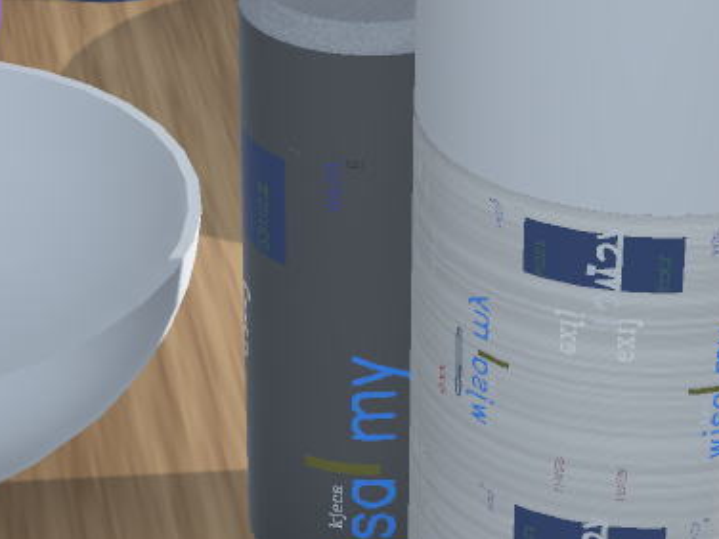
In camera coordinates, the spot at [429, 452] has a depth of 18.5 inches.
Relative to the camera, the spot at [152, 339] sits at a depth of 23.3 inches.
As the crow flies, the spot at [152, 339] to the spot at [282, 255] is 2.3 inches.
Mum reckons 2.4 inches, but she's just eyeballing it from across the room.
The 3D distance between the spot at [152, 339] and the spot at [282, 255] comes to 2.3 inches.
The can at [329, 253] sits 21.3 inches from the camera.
